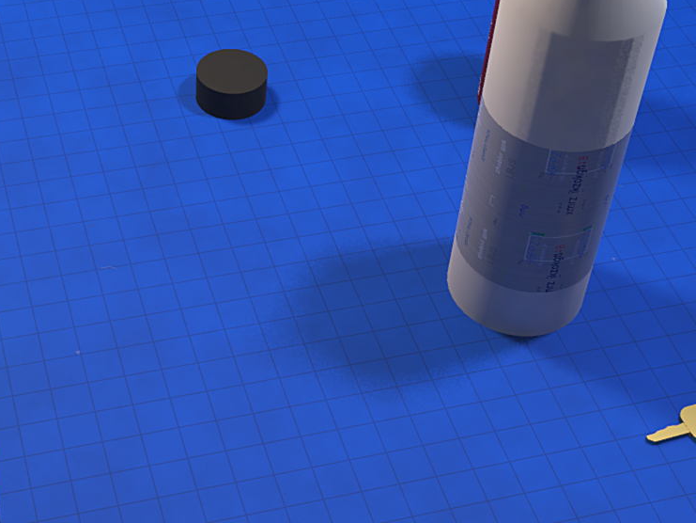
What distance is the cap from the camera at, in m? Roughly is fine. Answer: Its depth is about 1.08m.
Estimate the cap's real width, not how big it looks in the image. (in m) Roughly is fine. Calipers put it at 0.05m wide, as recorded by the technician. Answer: Based on your figure, 0.05m.
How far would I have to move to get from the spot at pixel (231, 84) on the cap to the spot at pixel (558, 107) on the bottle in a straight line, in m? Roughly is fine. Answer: It comes to 0.32m.
